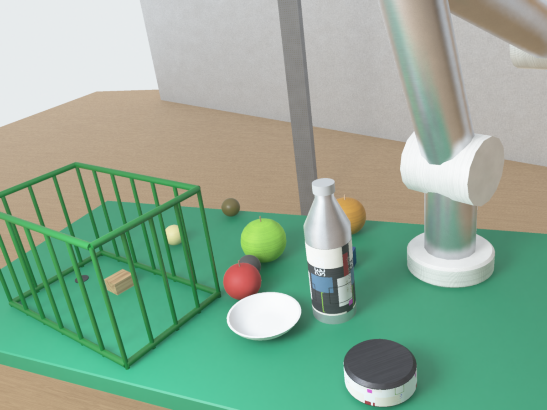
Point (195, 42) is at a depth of 488.1 cm.
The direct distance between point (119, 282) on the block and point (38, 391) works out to 110.5 cm.
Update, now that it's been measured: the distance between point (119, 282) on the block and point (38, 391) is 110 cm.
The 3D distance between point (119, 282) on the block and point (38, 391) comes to 110 cm.
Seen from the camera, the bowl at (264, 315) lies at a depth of 77.4 cm.
